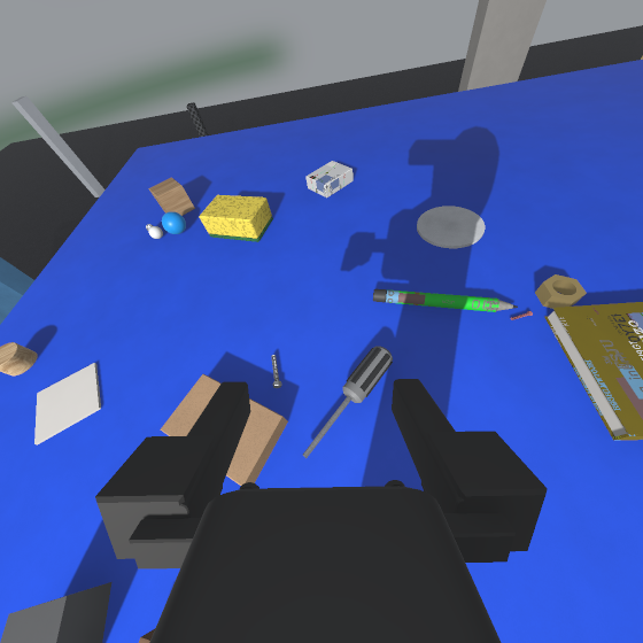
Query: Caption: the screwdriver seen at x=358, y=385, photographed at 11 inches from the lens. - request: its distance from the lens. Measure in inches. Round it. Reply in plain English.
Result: The depth at the screwdriver seen at x=358, y=385 is 11 inches.
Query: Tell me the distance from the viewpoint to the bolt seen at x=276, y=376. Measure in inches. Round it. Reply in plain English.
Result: Measured from the camera, the bolt seen at x=276, y=376 is 13 inches away.
